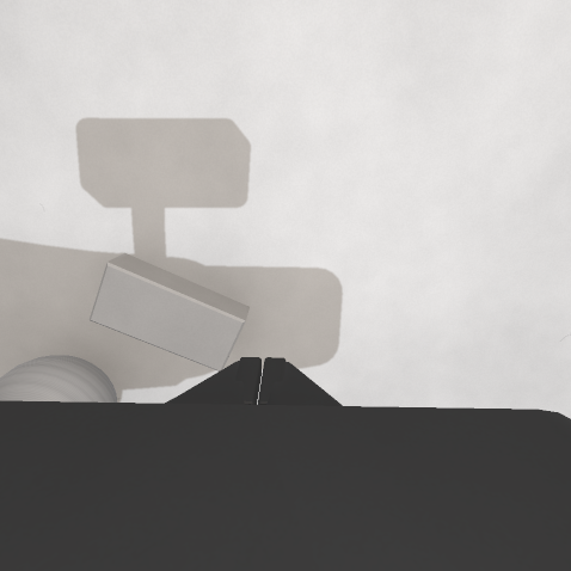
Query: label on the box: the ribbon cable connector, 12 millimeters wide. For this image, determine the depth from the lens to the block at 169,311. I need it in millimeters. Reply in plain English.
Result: Close to 170 millimeters.
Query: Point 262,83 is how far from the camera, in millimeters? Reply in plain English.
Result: Close to 160 millimeters.
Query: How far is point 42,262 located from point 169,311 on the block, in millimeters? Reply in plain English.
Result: Roughly 72 millimeters.
